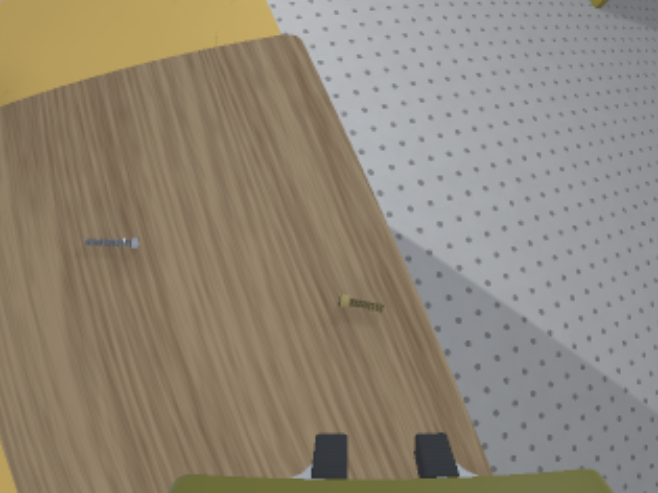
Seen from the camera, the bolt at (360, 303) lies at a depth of 375 mm.
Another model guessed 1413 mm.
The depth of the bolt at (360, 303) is 375 mm.
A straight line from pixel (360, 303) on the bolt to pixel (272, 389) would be 86 mm long.
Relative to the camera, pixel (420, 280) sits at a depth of 1084 mm.
